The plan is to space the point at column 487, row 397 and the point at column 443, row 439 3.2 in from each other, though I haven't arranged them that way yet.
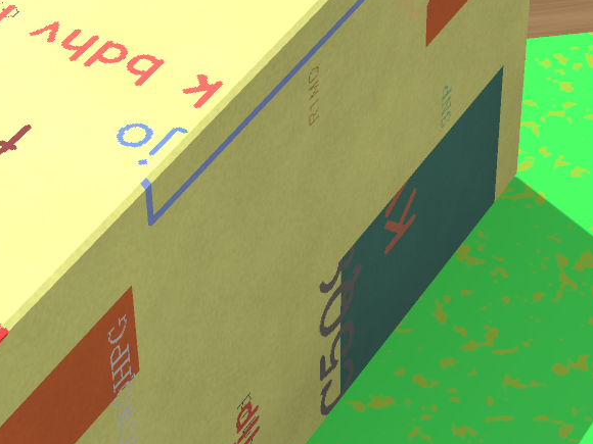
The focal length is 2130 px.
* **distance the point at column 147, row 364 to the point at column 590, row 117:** 6.4 in.
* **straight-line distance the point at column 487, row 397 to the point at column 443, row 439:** 0.5 in.
